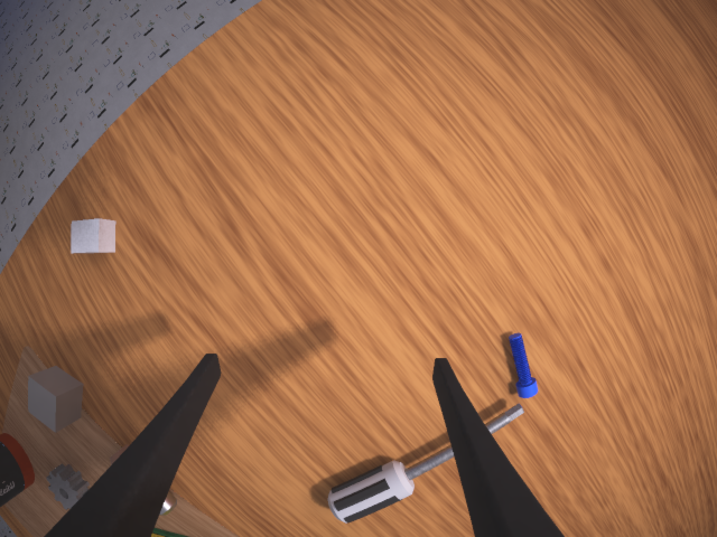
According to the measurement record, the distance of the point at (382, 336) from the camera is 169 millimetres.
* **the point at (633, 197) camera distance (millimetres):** 168
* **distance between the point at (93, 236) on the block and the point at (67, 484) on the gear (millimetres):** 171
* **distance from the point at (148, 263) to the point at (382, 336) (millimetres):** 125
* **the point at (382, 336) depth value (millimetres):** 169
